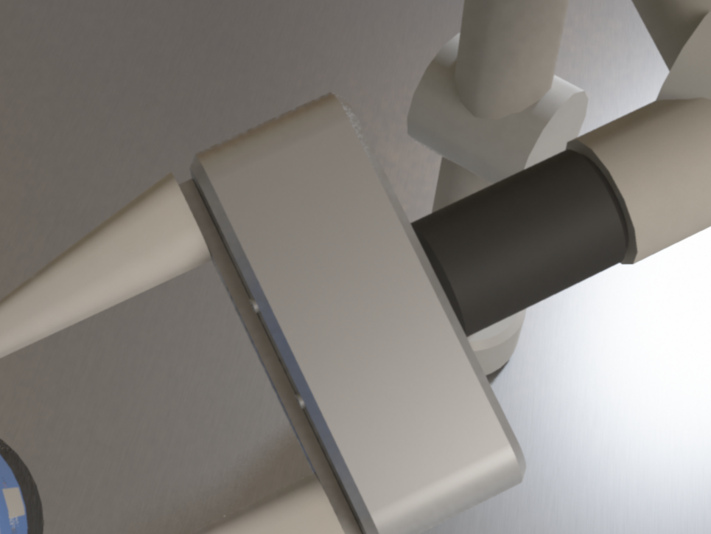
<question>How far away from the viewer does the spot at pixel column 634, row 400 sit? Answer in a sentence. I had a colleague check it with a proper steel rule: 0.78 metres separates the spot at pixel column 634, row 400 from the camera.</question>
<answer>Relative to the camera, the spot at pixel column 634, row 400 sits at a depth of 0.78 metres.</answer>
